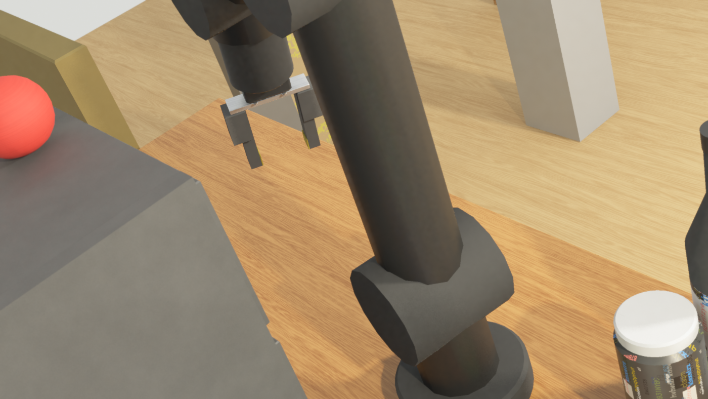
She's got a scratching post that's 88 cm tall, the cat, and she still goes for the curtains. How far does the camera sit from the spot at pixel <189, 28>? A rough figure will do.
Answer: 451 cm.
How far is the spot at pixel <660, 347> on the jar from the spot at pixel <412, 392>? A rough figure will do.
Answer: 29 cm.
